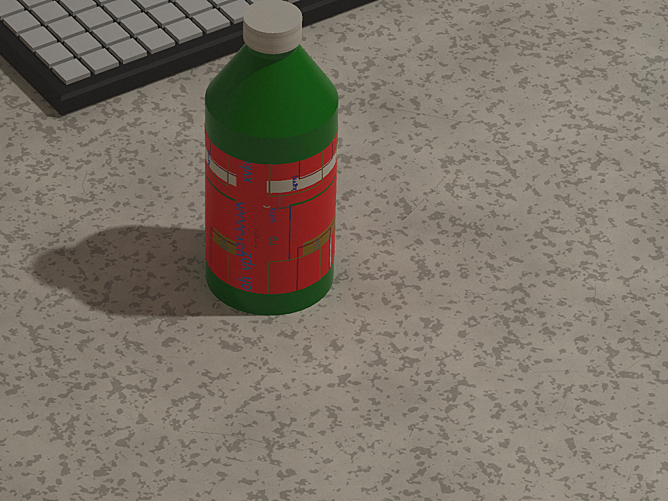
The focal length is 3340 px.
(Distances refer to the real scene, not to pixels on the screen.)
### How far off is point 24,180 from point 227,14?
18cm

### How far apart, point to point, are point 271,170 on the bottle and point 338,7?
30cm

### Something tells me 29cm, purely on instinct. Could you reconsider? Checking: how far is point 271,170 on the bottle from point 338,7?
30cm

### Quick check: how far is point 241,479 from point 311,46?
38cm

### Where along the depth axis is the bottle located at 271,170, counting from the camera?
172cm

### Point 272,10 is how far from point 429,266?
19cm

